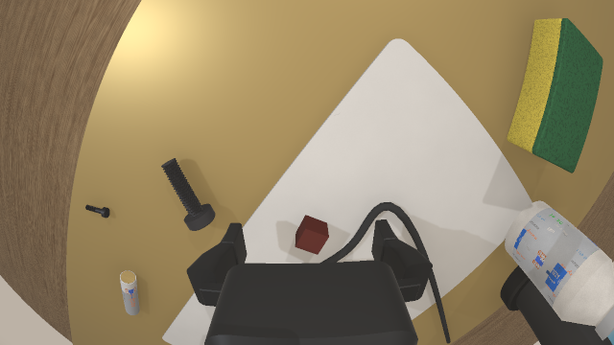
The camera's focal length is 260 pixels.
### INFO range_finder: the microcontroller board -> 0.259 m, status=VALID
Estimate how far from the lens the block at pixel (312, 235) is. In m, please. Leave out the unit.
0.167

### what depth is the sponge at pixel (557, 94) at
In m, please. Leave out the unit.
0.111

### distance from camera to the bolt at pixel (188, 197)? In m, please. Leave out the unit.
0.161

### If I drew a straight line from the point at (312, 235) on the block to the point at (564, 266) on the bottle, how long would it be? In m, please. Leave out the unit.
0.204

